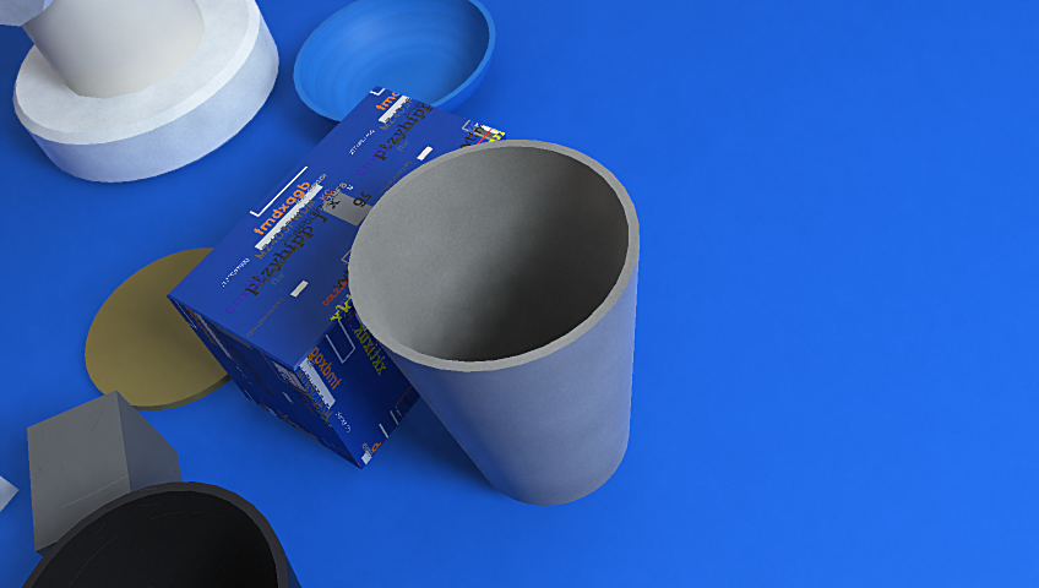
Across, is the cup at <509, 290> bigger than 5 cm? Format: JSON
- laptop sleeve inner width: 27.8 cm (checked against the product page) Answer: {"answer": true}
